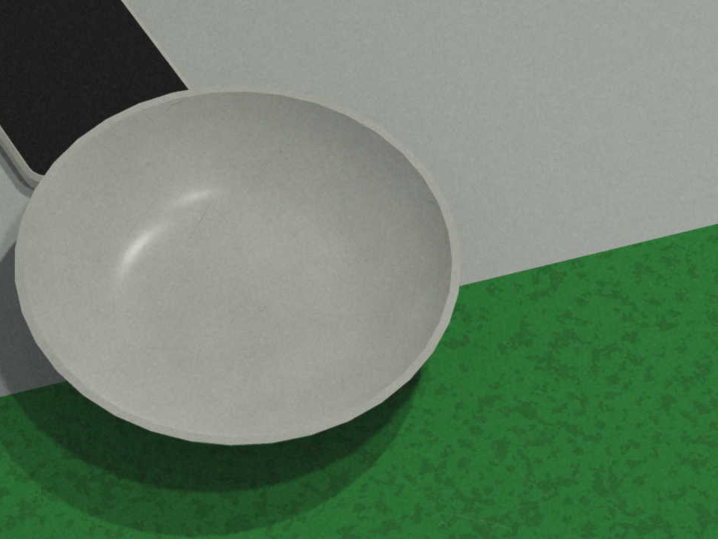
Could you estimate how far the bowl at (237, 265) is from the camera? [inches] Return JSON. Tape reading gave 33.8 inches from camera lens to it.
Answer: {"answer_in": 33.8}
